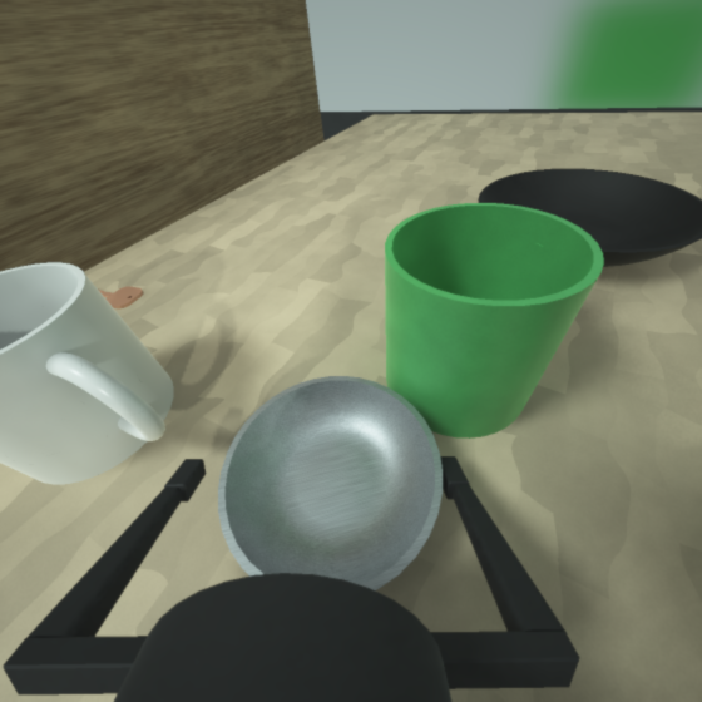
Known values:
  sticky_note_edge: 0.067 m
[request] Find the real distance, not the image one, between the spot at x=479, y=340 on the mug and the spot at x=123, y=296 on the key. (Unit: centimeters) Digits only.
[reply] 30.7
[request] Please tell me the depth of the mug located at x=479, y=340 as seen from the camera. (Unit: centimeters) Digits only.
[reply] 11
